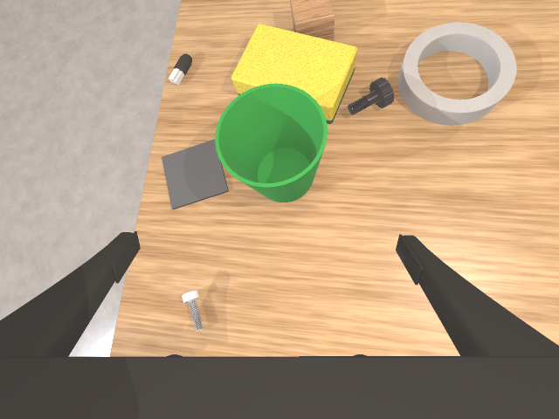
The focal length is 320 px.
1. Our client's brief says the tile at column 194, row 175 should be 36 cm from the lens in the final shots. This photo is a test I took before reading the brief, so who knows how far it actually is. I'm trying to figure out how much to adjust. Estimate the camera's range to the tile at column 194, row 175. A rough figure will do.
Approximately 35 cm.
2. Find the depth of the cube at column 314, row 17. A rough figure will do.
Approximately 33 cm.
